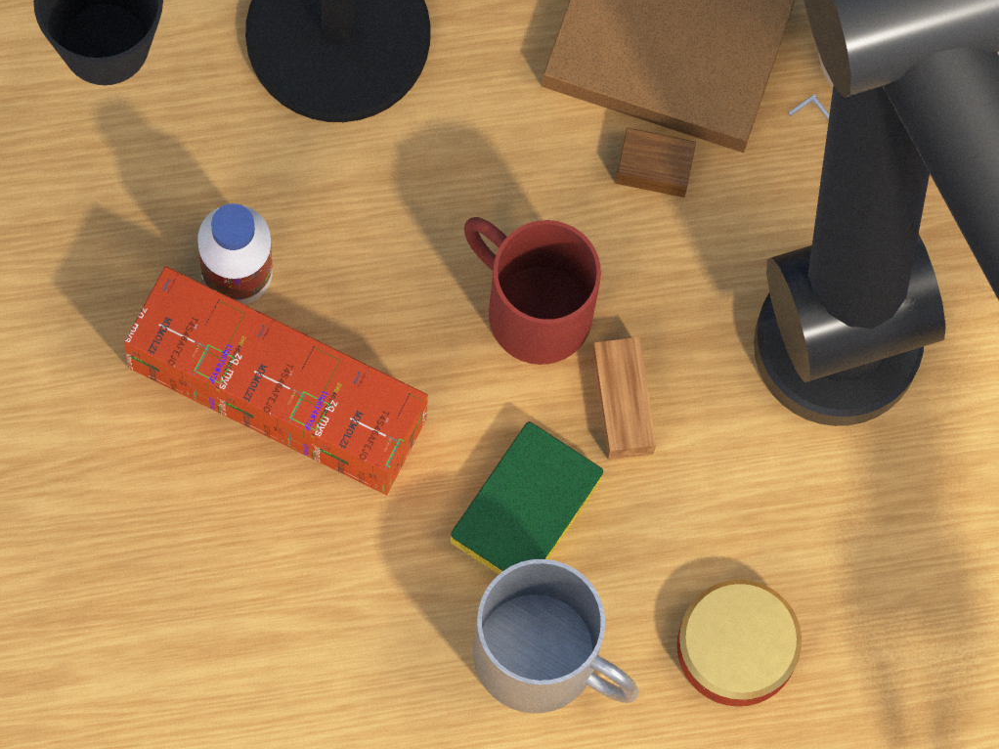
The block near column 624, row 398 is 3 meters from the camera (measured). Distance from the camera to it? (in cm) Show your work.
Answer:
Depth ~ 300.0 cm, as given
So the depth is 300.0 cm.
